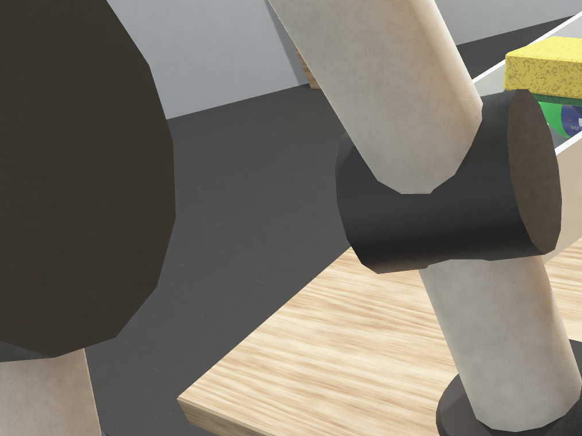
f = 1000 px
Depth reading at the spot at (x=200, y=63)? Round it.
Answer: 393 cm.
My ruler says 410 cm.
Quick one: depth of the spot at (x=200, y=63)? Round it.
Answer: 410 cm.
